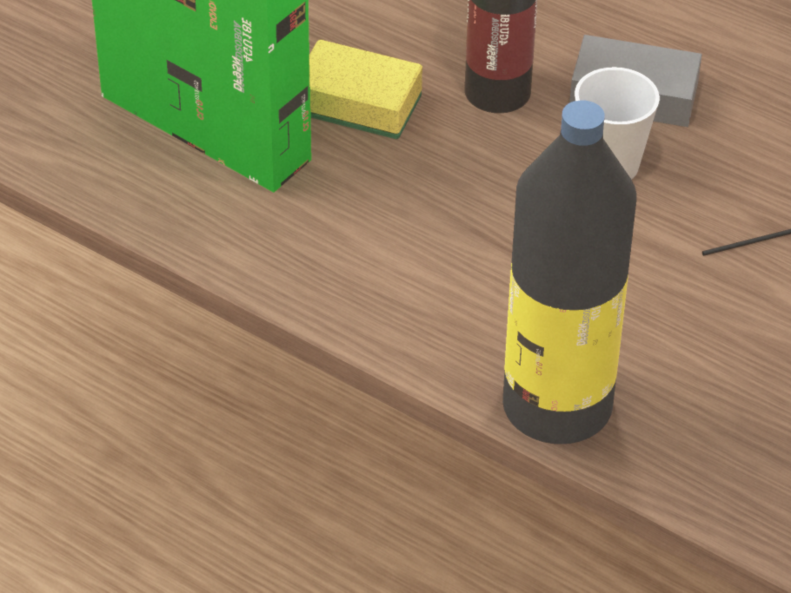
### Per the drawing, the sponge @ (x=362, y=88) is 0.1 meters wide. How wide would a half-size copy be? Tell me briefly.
That comes to 0.05 meters.

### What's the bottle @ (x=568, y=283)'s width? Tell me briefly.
The span of the bottle @ (x=568, y=283) from edge to edge is 0.09 meters.

